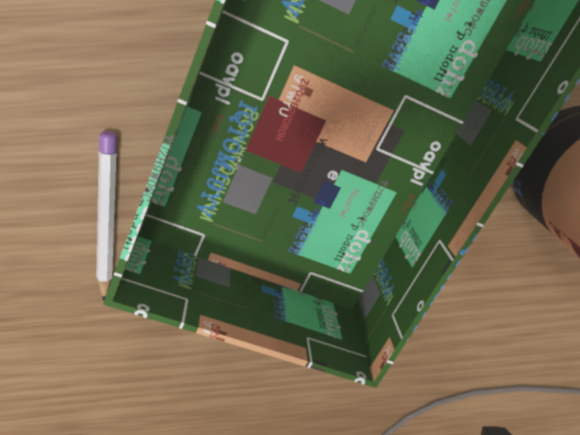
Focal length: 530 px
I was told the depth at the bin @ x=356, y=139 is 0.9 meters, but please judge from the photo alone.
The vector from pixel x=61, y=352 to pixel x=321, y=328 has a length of 0.158 meters.
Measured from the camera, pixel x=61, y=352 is 0.318 meters away.
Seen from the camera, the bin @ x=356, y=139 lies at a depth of 0.269 meters.
